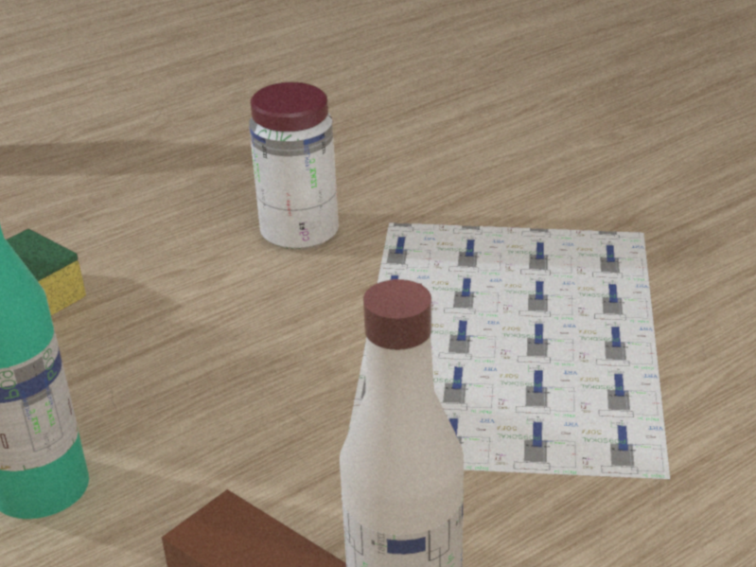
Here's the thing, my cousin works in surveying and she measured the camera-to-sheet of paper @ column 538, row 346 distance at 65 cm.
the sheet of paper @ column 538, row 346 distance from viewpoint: 65 cm.
